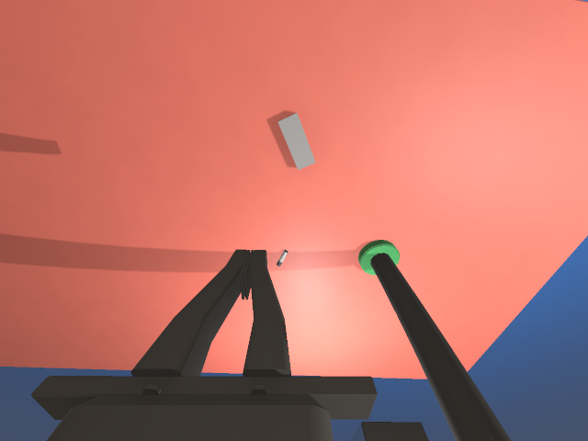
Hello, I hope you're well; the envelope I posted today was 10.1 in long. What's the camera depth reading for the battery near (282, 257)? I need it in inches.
approx. 18.9 in
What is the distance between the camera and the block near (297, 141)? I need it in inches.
approx. 14.1 in
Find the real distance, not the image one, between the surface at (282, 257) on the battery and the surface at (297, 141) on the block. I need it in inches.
approx. 10 in
